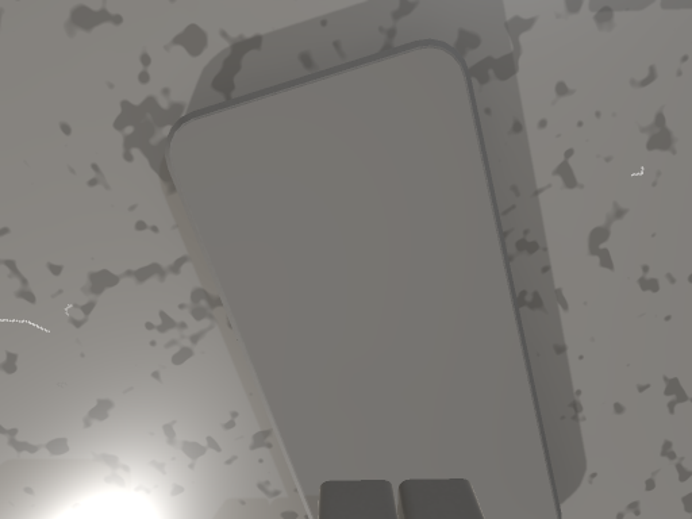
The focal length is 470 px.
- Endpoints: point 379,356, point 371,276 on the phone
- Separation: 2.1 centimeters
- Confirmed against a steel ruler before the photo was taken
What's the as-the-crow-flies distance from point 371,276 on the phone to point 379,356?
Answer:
2.1 centimeters
